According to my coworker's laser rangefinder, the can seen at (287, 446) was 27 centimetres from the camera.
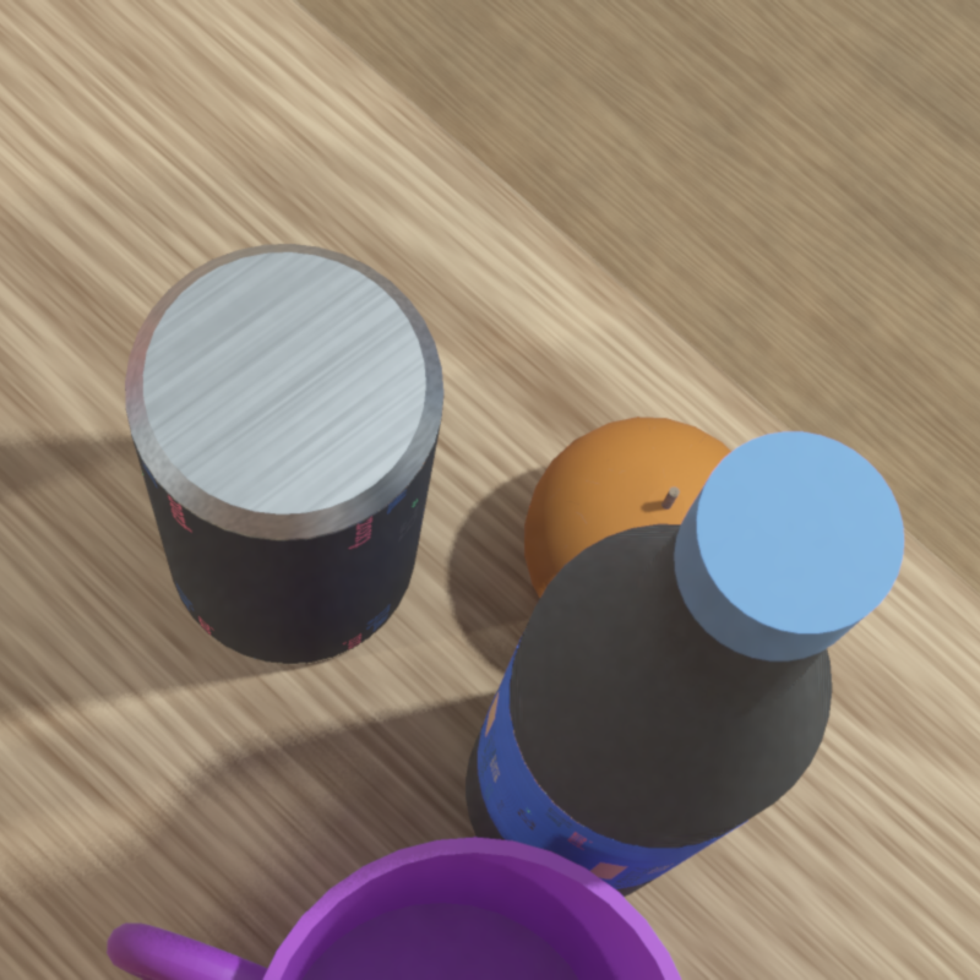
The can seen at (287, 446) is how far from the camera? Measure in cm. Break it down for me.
Distance from the camera = 27.0 cm (as stated)
So the depth is 27.0 cm.
